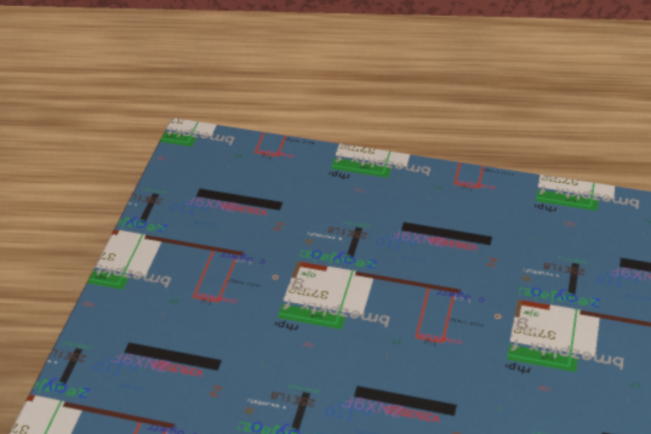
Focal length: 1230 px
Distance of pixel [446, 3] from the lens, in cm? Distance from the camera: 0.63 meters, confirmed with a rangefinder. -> 63
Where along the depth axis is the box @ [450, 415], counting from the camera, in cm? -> 30.7
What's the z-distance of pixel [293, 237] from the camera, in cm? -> 35.2
